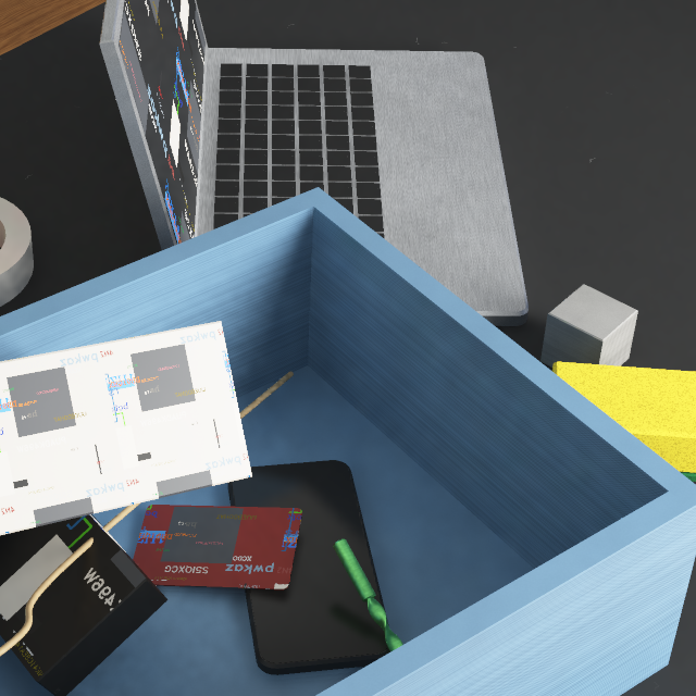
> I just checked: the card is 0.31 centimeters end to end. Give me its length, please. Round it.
About 9 centimeters, going by the photo. Is 0.31 centimeters a typo?
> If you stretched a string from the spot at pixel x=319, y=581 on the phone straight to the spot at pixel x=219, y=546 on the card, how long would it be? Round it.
6 centimeters.
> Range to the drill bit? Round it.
87 centimeters.
